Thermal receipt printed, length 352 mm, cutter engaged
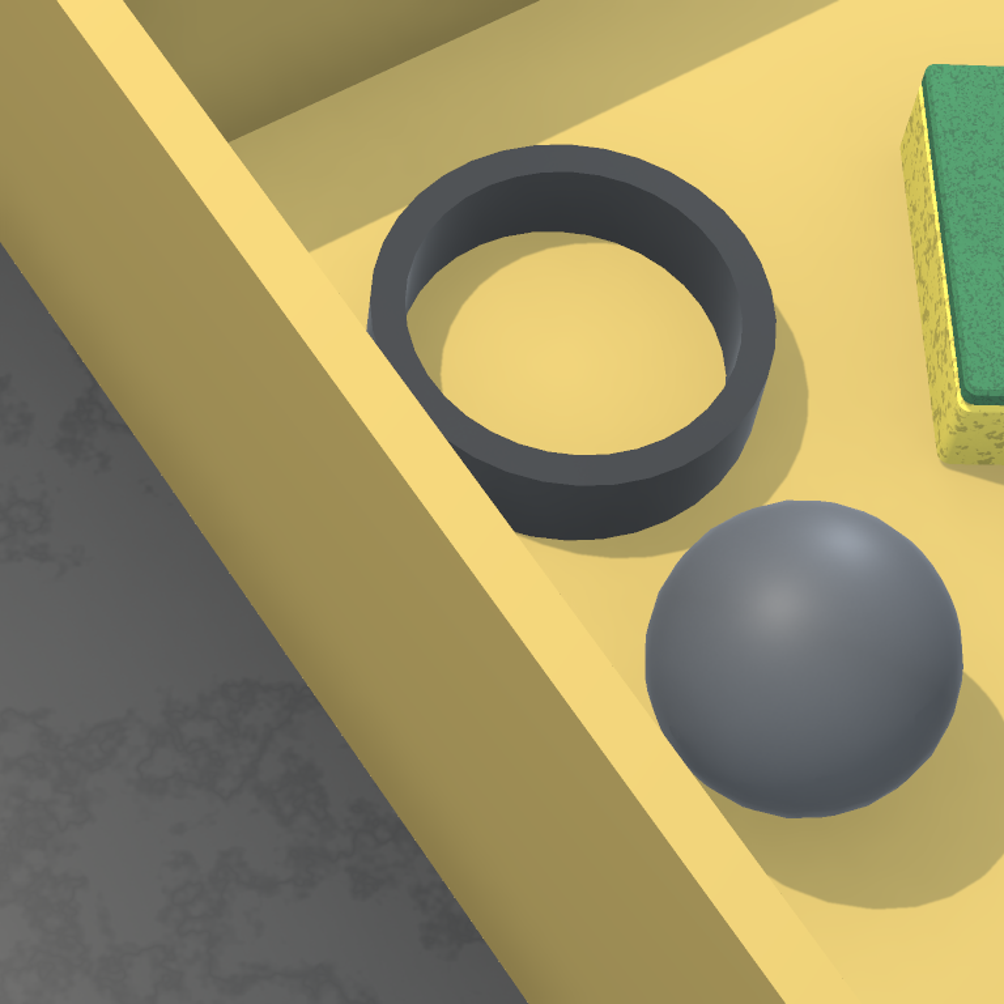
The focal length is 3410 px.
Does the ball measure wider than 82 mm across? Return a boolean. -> false
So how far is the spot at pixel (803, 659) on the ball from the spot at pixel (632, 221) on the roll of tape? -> approximately 152 mm
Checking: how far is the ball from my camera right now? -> approximately 681 mm
